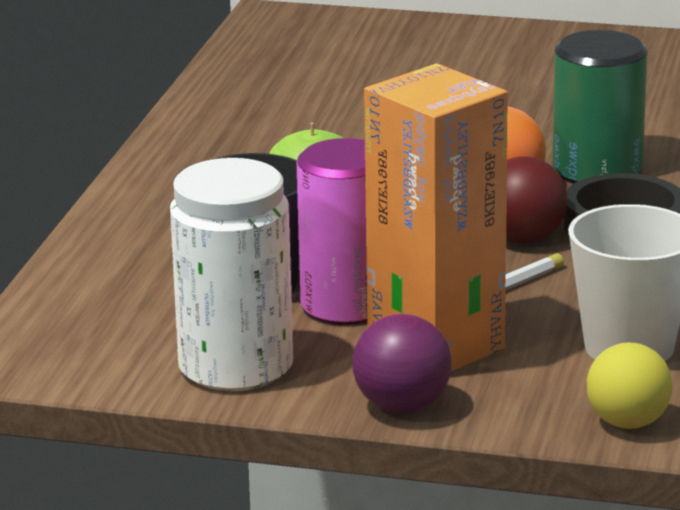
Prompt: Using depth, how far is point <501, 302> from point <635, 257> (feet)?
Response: 0.3 ft

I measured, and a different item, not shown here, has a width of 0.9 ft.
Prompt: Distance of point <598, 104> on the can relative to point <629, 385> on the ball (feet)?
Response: 1.3 ft

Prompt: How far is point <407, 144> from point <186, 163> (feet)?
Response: 1.4 ft

